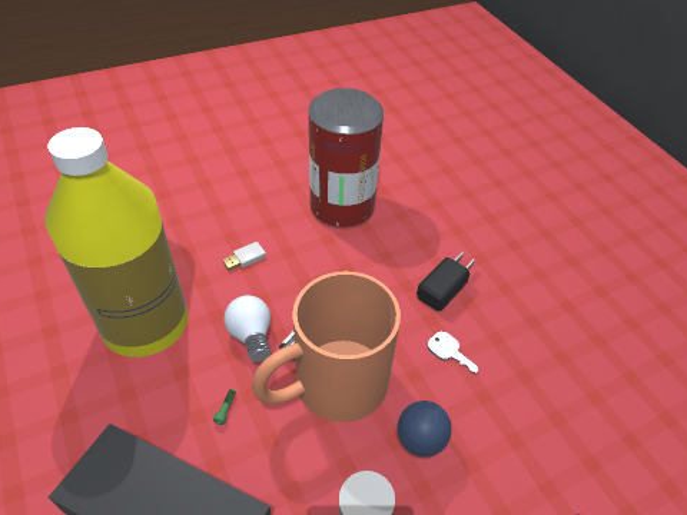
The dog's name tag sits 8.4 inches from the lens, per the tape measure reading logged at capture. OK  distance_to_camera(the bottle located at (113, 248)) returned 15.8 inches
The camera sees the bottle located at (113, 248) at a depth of 15.8 inches.
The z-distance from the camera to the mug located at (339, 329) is 19.5 inches.
